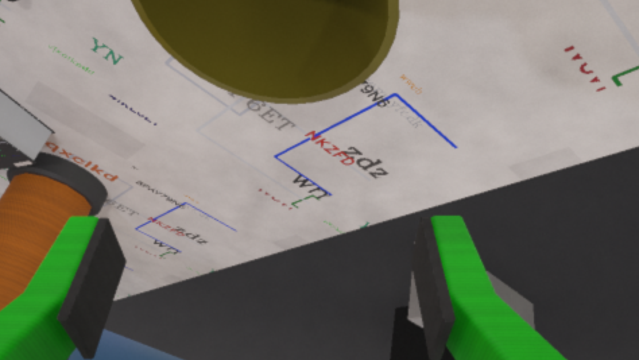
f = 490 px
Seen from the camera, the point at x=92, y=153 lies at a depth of 42 cm.
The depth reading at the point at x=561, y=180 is 140 cm.
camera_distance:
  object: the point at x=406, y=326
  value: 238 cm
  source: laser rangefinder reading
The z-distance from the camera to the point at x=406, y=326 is 238 cm.
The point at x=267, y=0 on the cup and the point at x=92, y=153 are 29 cm apart.
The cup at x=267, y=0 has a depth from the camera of 19 cm.
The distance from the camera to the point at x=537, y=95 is 27 cm.
